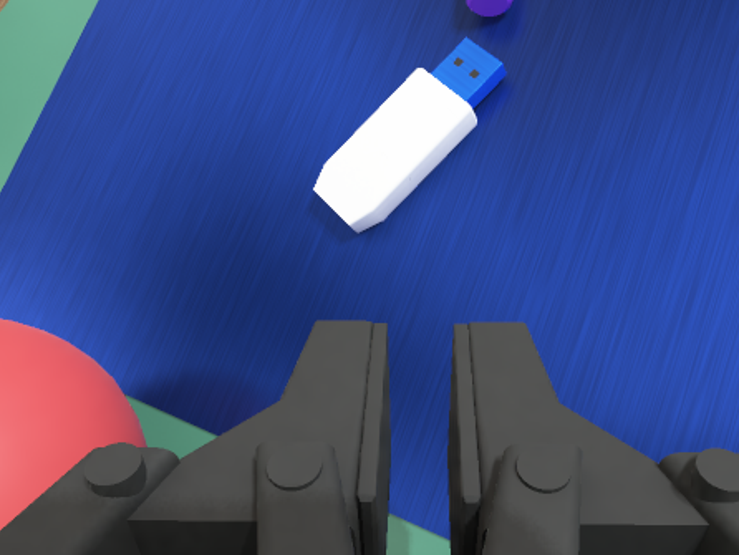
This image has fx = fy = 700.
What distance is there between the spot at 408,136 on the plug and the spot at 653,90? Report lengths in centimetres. ~5.2 cm
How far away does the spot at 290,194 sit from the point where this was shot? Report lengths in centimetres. Close to 16.9 cm.
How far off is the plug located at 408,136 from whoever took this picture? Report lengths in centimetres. Roughly 15.2 cm from the viewpoint.
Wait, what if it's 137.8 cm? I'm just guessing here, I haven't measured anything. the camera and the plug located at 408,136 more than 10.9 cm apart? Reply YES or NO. YES.
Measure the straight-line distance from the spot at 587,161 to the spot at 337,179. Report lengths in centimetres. 5.4 cm
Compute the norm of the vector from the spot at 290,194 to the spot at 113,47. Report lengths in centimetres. My estimate is 8.3 cm.
